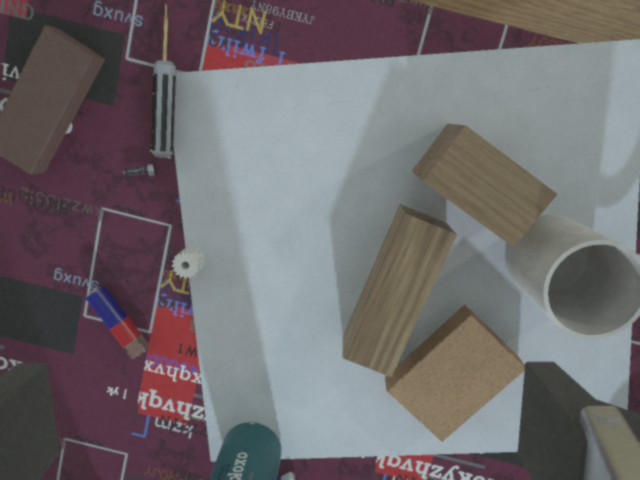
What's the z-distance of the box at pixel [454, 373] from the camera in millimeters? 467 millimetres.
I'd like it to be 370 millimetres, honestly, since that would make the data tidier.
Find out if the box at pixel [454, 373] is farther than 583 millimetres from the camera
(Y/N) N.
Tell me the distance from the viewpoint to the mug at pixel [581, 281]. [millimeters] 462 millimetres.
